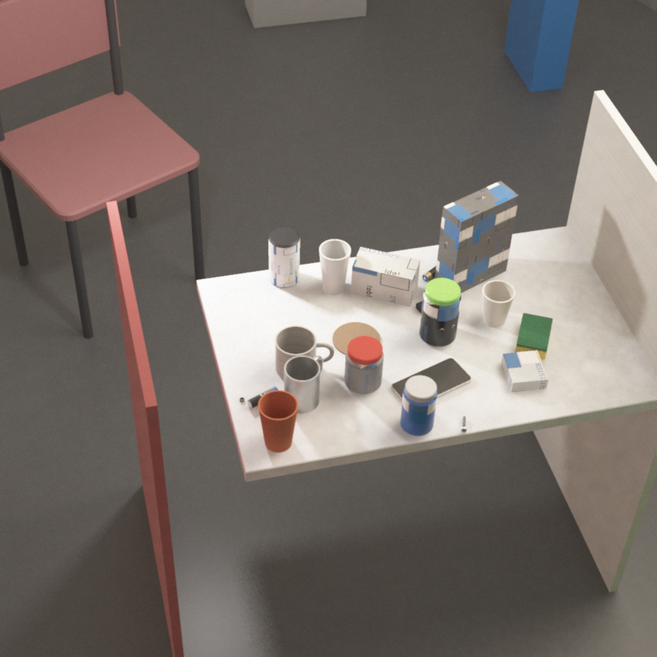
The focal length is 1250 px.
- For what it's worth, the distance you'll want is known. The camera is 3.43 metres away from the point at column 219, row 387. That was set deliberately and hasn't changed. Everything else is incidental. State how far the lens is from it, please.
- From what you told me, 3.43 metres.
